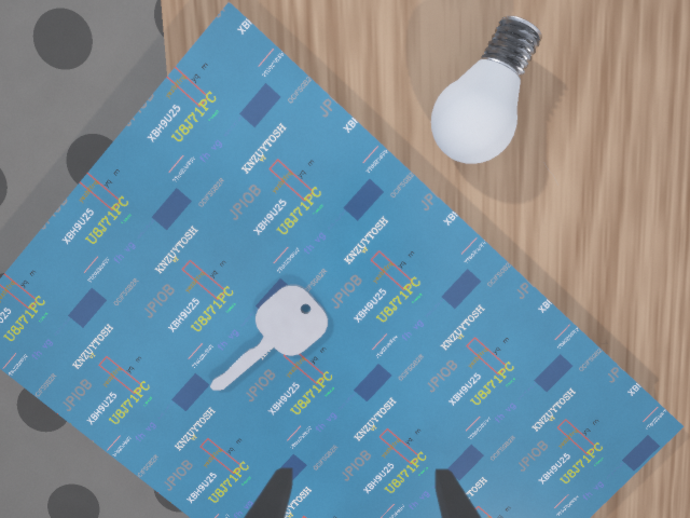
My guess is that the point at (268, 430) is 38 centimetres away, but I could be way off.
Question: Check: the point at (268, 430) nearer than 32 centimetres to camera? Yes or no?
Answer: Yes.

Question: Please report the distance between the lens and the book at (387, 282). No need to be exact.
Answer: The book at (387, 282) sits about 19 centimetres away.

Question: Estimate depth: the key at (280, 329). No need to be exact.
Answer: About 19 centimetres from the camera.

